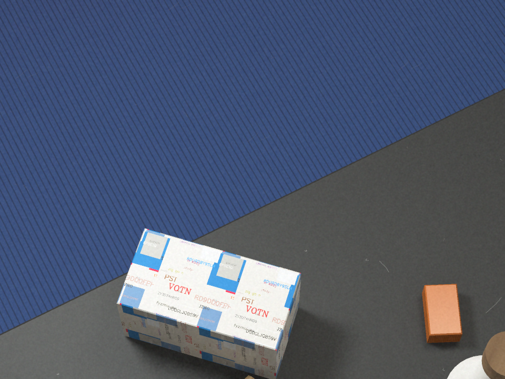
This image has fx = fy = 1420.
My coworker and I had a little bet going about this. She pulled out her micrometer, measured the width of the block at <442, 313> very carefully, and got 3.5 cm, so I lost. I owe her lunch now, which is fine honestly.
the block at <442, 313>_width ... 3.5 cm
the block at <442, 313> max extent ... 5.6 cm
